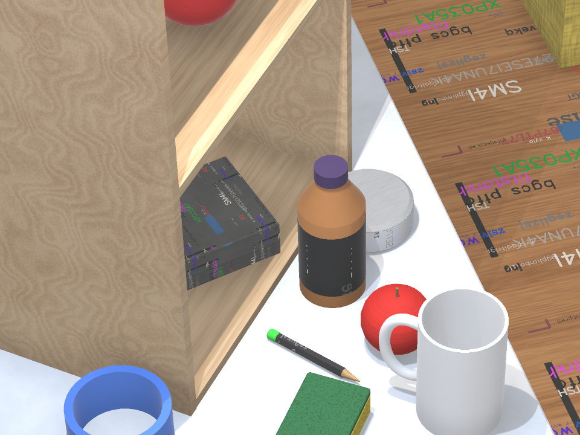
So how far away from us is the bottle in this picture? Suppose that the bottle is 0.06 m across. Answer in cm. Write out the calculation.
True size ≈ 6.0 cm (your figure)
Opposite edges: (298, 231), (365, 231)
Apparent size = 365 − 298 = 67 px
Focal length ≈ 2240 px
Depth = focal length × true size ÷ apparent size = 2240 × 6.0 ÷ 67 = 200.6 cm
